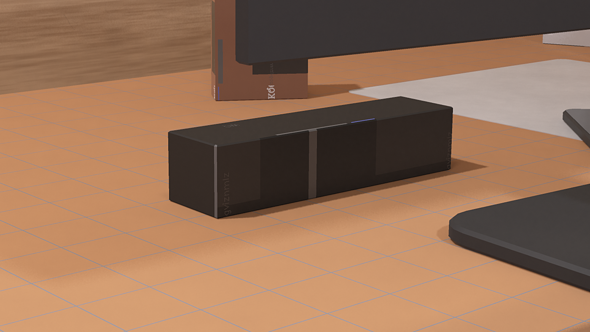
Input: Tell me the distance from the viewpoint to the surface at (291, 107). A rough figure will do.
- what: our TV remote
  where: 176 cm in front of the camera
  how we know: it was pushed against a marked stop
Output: 95 cm
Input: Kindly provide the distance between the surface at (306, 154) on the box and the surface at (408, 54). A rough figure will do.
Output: 58 cm
